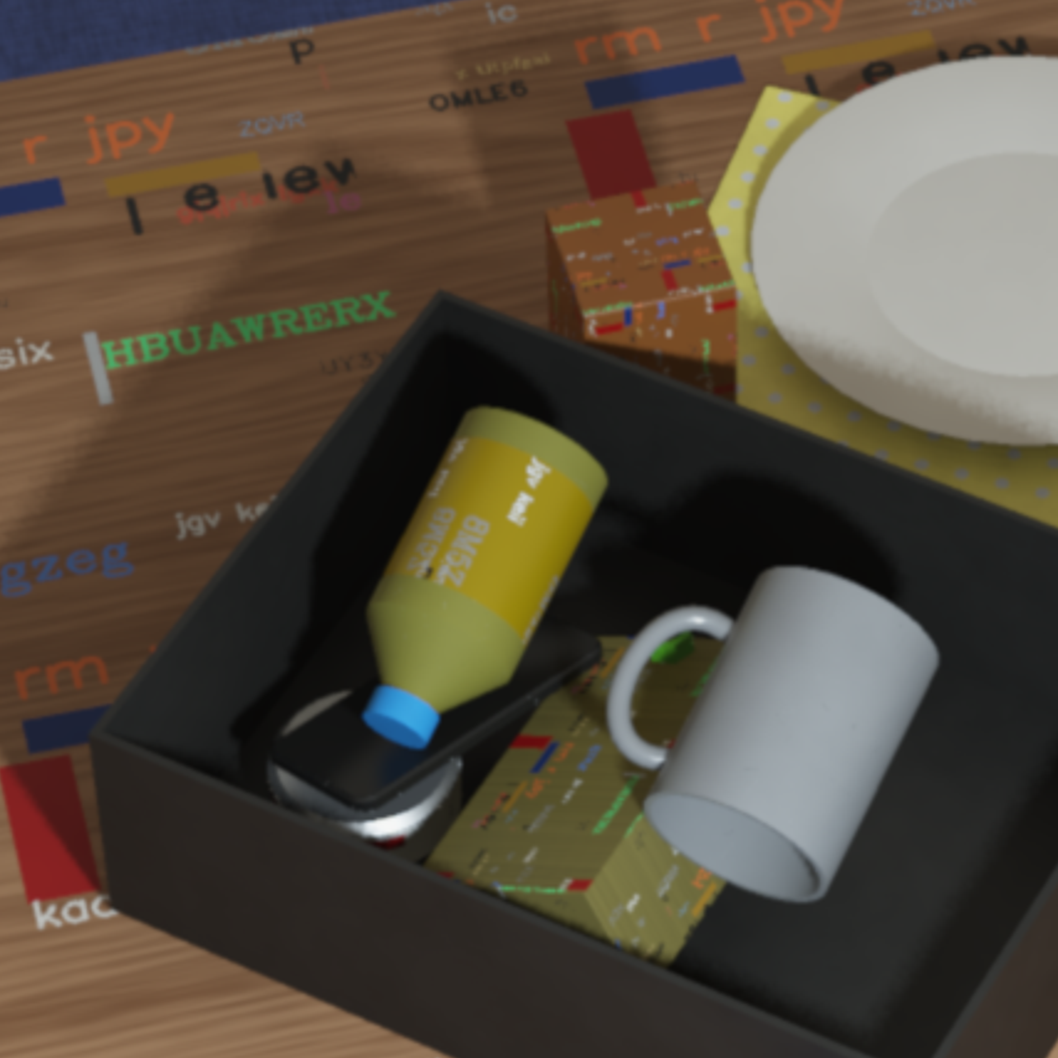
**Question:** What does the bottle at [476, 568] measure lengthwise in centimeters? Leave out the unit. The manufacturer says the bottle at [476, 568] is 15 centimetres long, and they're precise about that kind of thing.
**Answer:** 15

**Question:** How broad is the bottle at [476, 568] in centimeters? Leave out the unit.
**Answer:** 7

